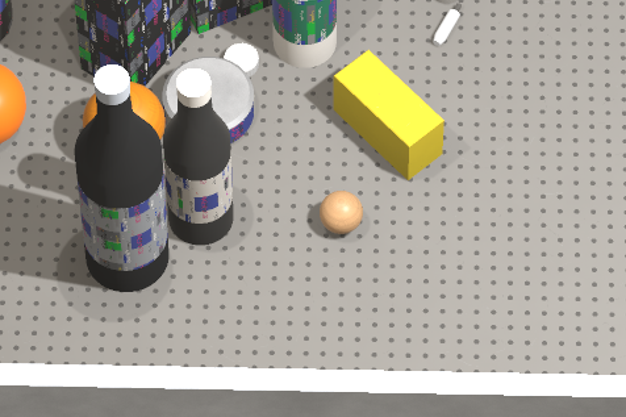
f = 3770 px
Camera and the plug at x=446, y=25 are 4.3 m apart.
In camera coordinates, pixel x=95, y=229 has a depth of 4.04 m.
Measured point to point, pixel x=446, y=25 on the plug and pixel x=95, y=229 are 0.52 m apart.
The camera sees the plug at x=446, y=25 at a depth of 4.3 m.
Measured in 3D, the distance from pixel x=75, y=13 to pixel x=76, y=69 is 0.12 m.
